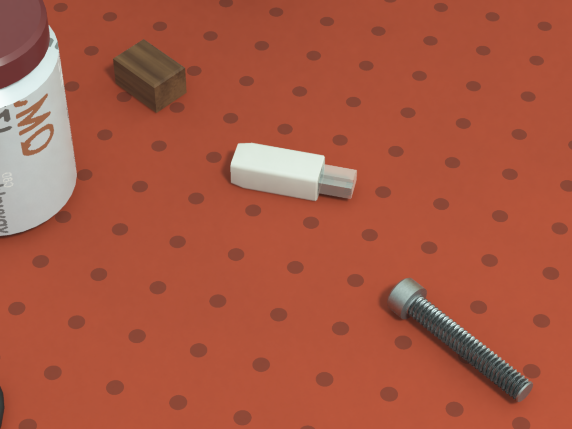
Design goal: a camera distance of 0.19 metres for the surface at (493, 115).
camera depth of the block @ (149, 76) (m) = 0.66
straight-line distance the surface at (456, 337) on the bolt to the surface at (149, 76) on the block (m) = 0.194
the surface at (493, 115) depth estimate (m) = 0.67
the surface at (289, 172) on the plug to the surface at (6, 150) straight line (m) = 0.124
